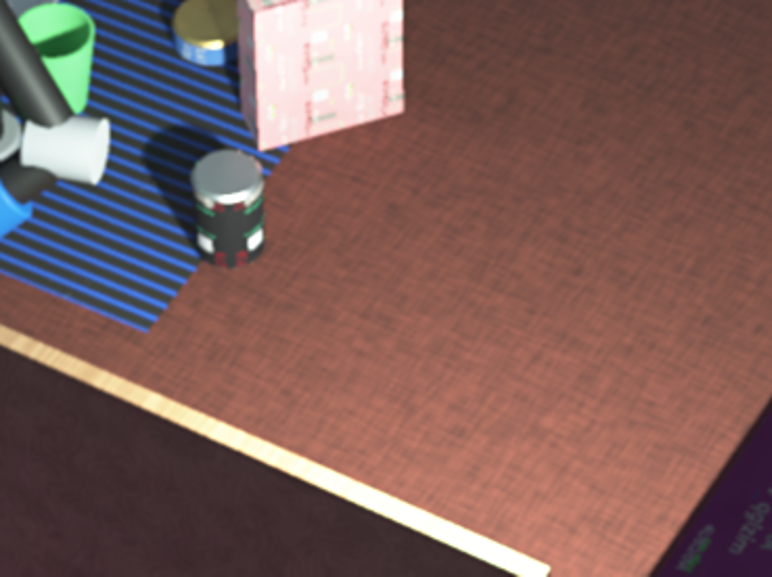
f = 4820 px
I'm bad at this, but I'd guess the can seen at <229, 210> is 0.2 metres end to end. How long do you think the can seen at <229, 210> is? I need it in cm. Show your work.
Depth ≈ 501.8 cm
Endpoints: (226, 151), (230, 268)
Span in pixels = sqrt((230 - 226)^2 + (268 - 151)^2) = 117 px
Actual span = depth * span in pixels / focal length = 501.8 * 117 / 4820 = 12.2 cm
